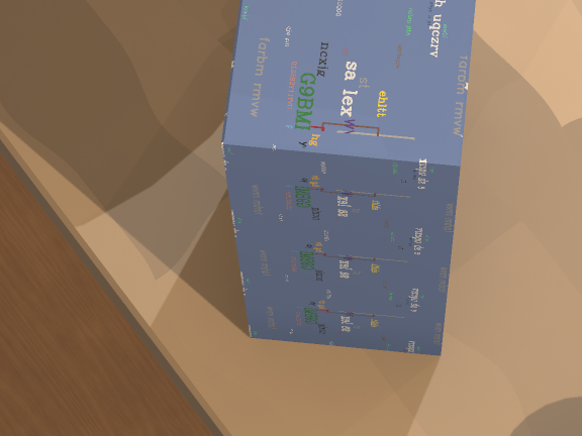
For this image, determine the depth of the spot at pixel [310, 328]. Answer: 31.1 inches.
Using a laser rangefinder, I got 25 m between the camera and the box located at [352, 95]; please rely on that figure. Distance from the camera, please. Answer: 25 m can't be right. It looks like about 25.4 inches.
